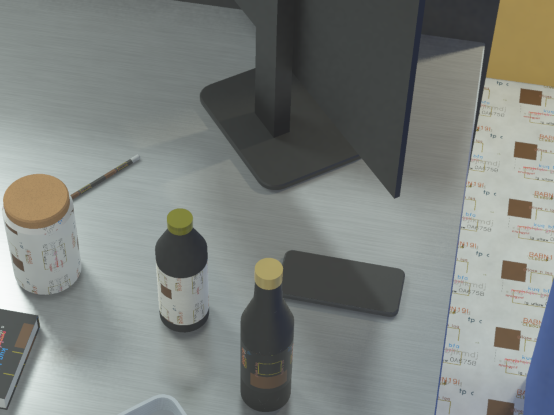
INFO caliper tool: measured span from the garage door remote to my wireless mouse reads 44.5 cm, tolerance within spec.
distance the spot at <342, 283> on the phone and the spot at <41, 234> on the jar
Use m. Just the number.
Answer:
0.38
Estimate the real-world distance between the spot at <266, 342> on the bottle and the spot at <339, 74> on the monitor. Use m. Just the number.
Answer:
0.37
